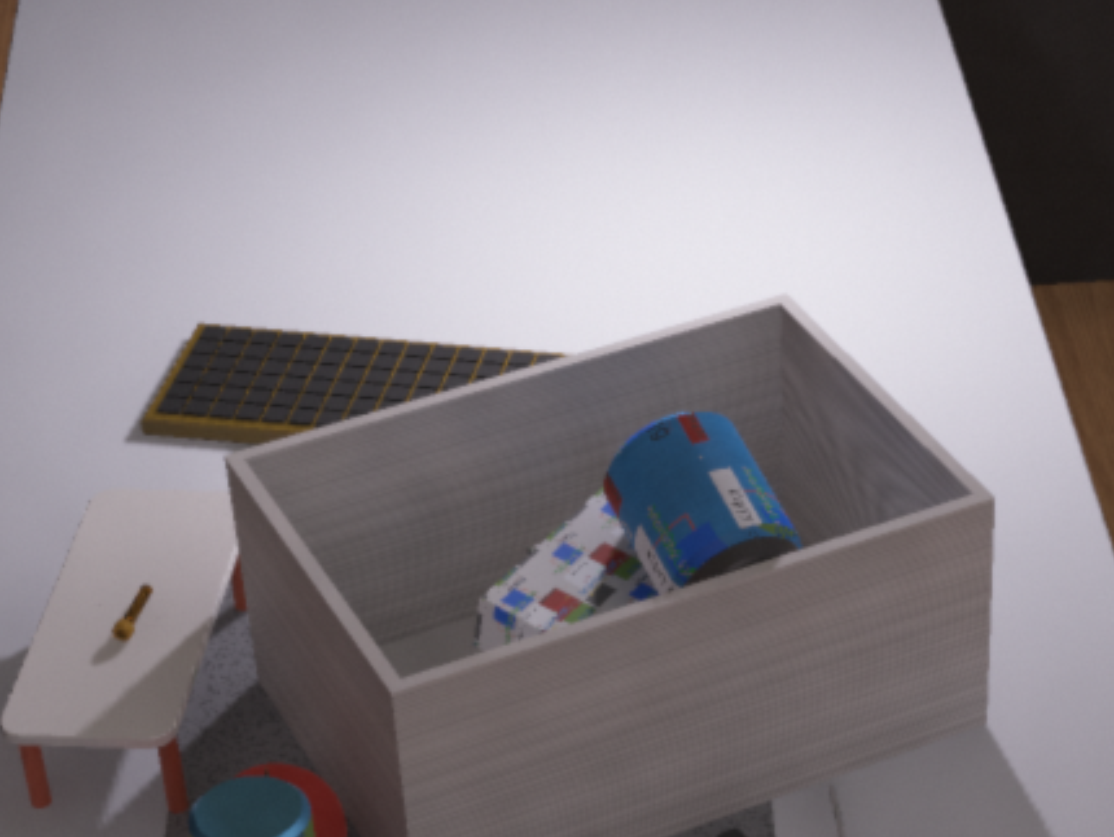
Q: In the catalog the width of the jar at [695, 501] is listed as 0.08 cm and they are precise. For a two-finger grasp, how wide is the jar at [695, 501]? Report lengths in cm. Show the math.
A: 0.08 cm can't be right, so I'll go by the picture.
Distance ≈ 183.3 cm
Edge pixels: (631, 538), (758, 468)
Span in the image = sqrt((758 - 631)^2 + (538 - 468)^2) = 145 px
Focal length ≈ 3170 px
Actual span = distance * span in the image / focal length = 183.3 * 145 / 3170 = 8.4 cm
